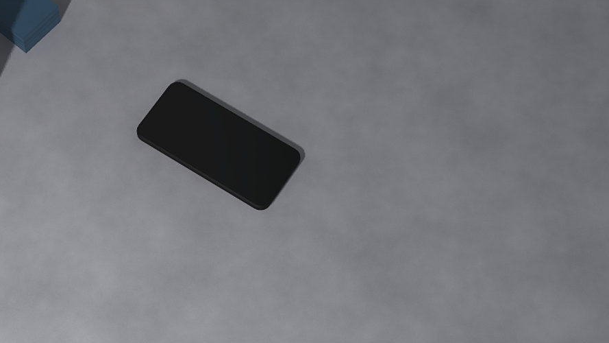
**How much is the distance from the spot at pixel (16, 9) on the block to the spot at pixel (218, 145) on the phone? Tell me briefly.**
Looks like 23 centimeters.

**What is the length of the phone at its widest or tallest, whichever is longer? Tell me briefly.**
Roughly 14 centimeters at its longest.

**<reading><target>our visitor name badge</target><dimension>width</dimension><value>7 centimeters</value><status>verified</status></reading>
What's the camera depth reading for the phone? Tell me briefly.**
The phone sits about 126 centimeters away.

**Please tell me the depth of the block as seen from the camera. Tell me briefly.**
I'd say 130 centimeters.

